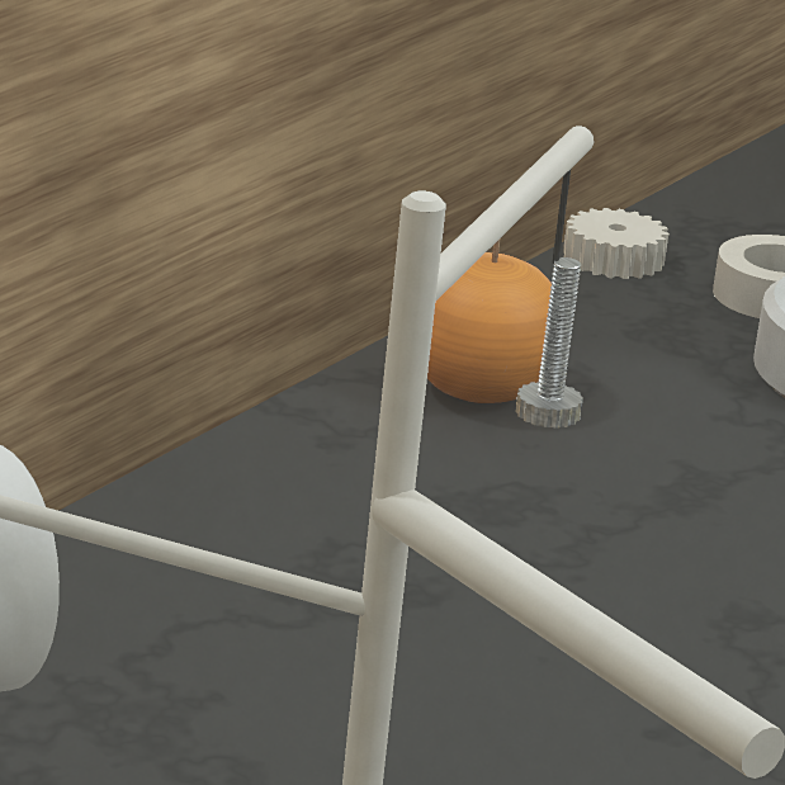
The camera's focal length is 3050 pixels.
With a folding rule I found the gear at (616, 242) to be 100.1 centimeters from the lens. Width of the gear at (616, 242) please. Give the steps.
Distance from the camera: about 100.1 cm (from the question)
Opposite edges: (565, 237), (665, 249)
Span in pixels = sqrt((665 - 565)^2 + (249 - 237)^2) = 101 px
Actual span = distance from the camera * span in pixels / focal length = 100.1 * 101 / 3050 = 3.3 cm
